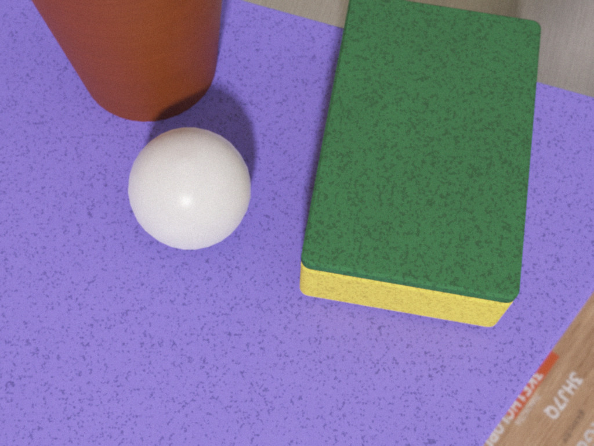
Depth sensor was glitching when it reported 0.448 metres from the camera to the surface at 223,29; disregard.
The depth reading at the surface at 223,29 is 0.366 metres.
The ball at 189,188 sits 0.292 metres from the camera.
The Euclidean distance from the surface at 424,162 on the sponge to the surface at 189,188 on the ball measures 0.081 metres.
